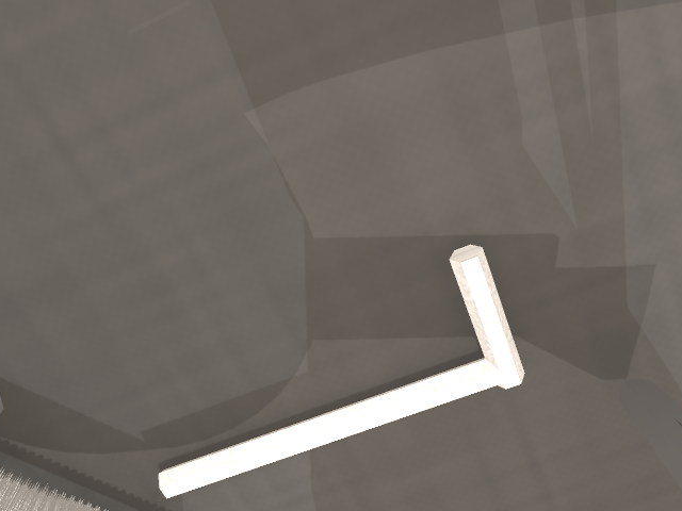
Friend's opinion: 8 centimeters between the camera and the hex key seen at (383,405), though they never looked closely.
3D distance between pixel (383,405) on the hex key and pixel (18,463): 6.7 centimeters
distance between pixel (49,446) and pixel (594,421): 9.7 centimeters
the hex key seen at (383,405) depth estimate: 10.7 centimeters
